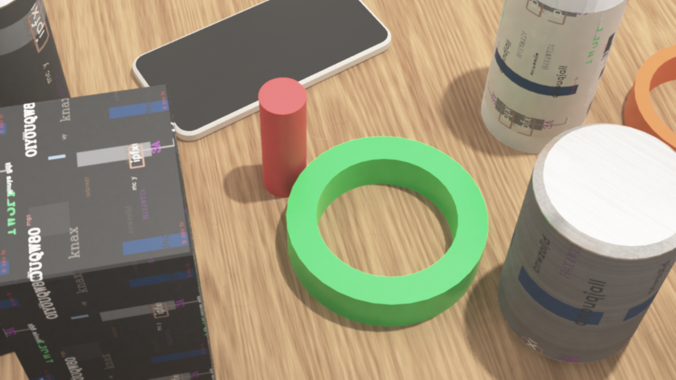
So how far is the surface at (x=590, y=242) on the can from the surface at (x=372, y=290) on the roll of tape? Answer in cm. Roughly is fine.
Approximately 12 cm.
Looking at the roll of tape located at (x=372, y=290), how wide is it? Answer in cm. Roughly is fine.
Approximately 11 cm.
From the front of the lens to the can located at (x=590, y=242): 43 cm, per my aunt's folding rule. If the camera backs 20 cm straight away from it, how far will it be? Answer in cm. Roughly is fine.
63 cm.
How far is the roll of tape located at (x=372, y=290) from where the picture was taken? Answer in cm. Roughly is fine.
Approximately 51 cm.
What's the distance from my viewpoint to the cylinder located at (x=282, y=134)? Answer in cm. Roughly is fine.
Approximately 53 cm.
